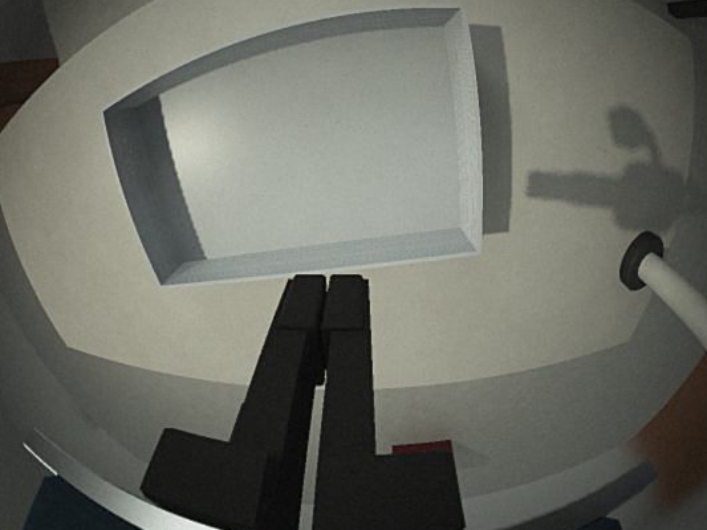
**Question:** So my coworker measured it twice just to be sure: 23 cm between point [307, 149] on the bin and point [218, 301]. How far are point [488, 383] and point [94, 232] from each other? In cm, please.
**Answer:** 183.2 cm

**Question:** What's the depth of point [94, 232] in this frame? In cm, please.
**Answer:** 30.6 cm

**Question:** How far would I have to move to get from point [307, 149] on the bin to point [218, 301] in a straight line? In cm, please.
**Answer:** 23 cm

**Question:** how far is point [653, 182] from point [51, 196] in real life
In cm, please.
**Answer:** 92.3 cm

